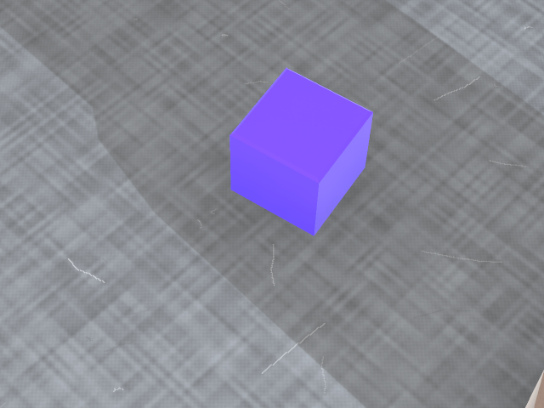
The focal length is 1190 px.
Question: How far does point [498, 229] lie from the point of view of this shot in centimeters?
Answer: 38.8 cm.

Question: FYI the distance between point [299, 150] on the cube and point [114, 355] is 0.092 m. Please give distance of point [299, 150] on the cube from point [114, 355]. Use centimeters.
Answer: 9.2 cm.

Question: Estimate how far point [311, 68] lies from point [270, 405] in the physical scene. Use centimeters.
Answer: 14.2 cm.

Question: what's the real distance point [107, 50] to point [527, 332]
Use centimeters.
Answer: 19.4 cm.

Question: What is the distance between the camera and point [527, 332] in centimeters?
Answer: 40.3 cm.

